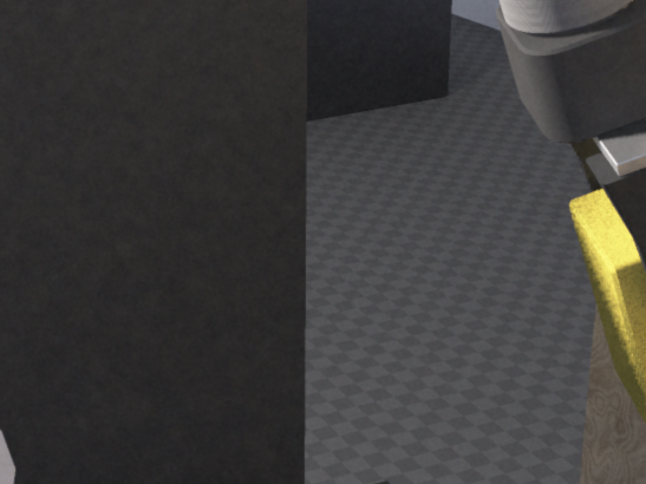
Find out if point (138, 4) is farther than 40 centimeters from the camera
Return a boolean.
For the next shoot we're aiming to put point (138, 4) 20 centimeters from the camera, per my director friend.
true
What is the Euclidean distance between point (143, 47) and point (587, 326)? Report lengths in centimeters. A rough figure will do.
Approximately 183 centimeters.
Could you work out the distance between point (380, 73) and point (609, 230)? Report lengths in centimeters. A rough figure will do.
Estimated: 275 centimeters.
